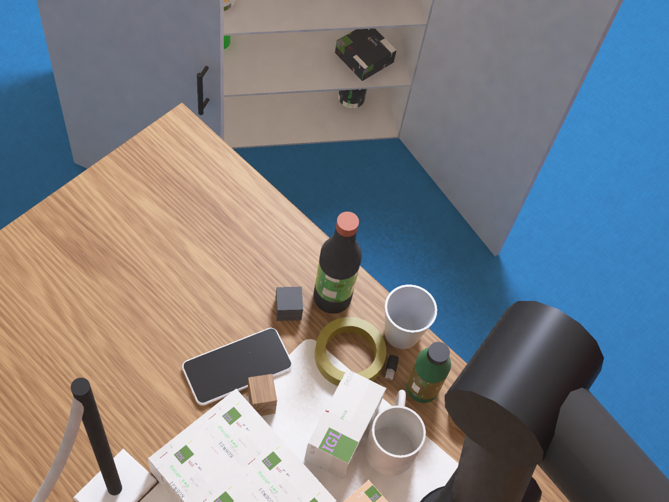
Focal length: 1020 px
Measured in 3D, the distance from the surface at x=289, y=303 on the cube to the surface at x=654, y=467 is 70.8cm.
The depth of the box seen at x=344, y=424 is 141.3cm.
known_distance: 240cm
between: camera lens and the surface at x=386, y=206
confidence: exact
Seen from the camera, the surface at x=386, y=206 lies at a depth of 240cm.
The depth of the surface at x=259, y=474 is 129.9cm.
